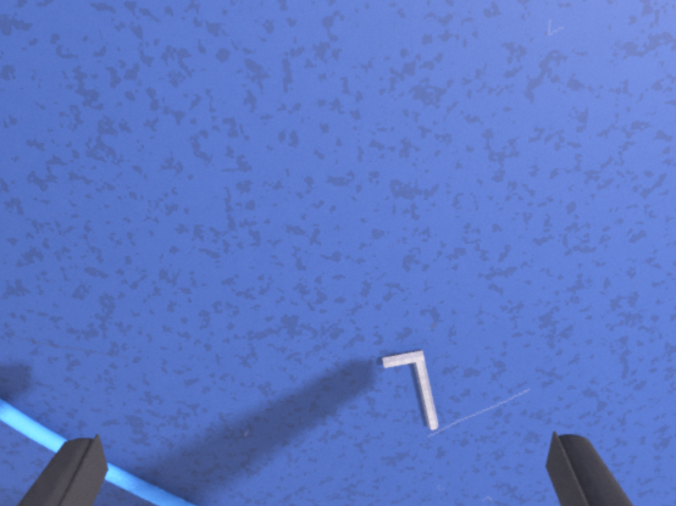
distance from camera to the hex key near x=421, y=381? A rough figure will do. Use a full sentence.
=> The hex key near x=421, y=381 has a depth from the camera of 19 cm.
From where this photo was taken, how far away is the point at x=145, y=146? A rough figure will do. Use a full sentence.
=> The point at x=145, y=146 is at a depth of 15 cm.
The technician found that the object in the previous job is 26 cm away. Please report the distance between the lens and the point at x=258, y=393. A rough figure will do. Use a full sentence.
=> The scene depth at the point at x=258, y=393 is 19 cm.
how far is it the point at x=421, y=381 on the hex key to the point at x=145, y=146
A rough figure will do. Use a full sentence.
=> The 3D distance between the point at x=421, y=381 on the hex key and the point at x=145, y=146 comes to 11 cm.
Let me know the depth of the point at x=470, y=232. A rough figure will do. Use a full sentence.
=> Along the camera's viewing axis, the point at x=470, y=232 is 16 cm out.
